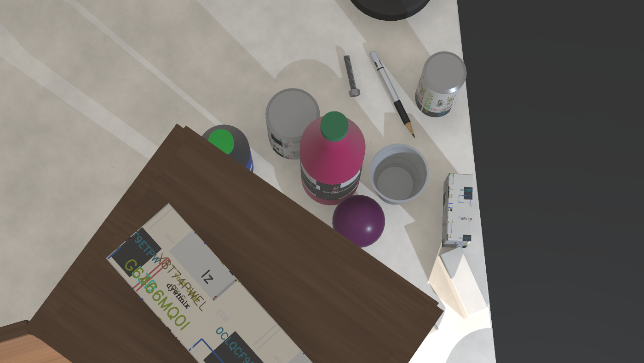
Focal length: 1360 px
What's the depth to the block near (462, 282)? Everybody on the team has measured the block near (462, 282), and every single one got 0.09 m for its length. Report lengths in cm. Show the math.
Actual size = 9.0 cm, as given
Endpoints: (448, 251), (476, 313)
Size in pixels = √((476 − 448)² + (313 − 251)²) = 68 px
Distance from the camera = focal length × actual size ÷ size in pixels = 1360 × 9.0 ÷ 68 = 180.0 cm
